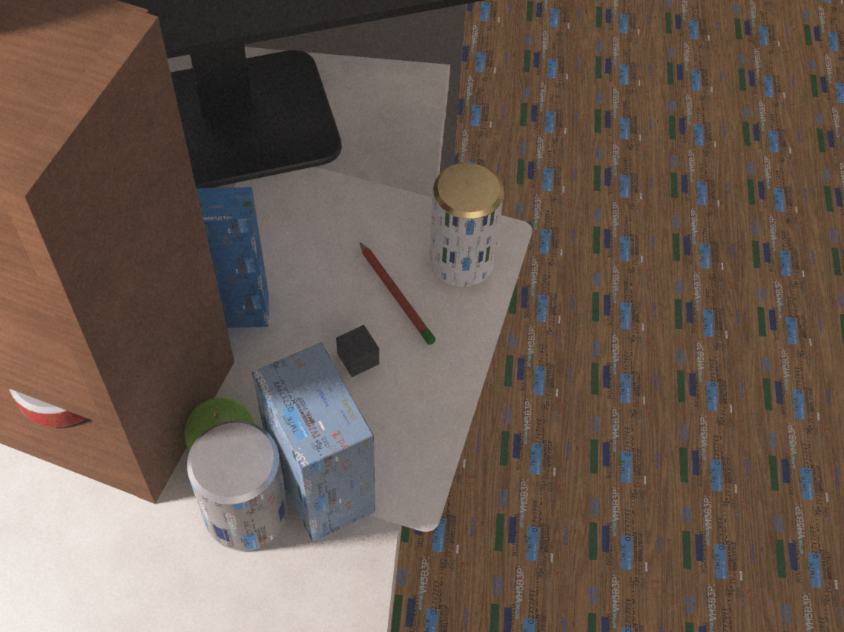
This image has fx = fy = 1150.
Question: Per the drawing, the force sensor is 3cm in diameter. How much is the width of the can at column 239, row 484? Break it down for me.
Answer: Distance from the camera ≈ 92.6 cm
Opposite edges: (195, 496), (282, 474)
Span in the image = √((282 − 195)² + (496 − 474)²) = 90 px
Physical span = distance from the camera × span in the image / focal length = 92.6 × 90 / 1150 = 7.2 cm
